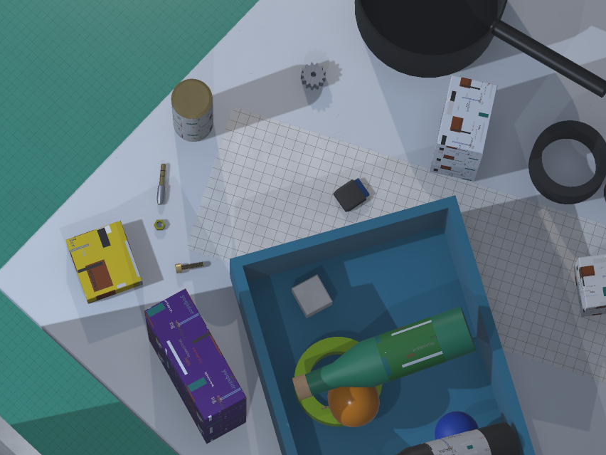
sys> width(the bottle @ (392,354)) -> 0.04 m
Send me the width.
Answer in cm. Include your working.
Real size: about 4.0 cm (given)
Answer: 4.0 cm
